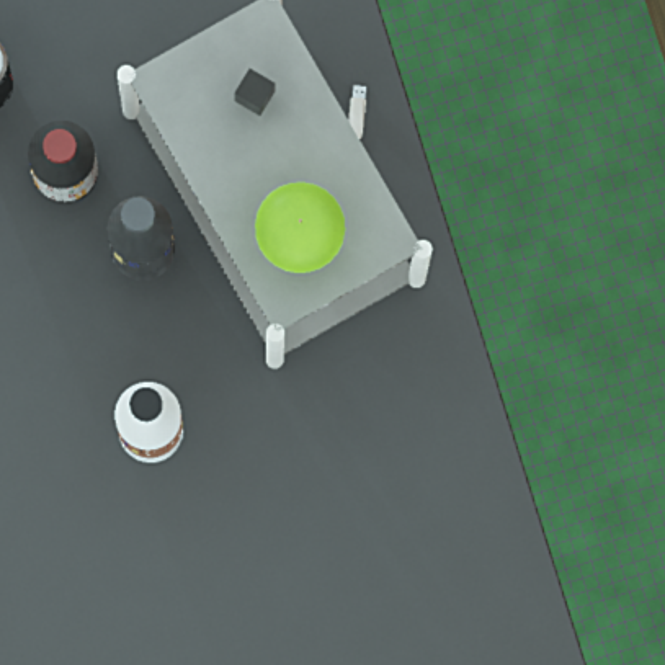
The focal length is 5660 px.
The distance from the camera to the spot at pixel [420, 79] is 5.99 m.
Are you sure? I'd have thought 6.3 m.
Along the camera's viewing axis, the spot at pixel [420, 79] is 5.99 m out.
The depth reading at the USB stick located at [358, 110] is 5.35 m.
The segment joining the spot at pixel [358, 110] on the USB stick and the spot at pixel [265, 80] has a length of 0.26 m.
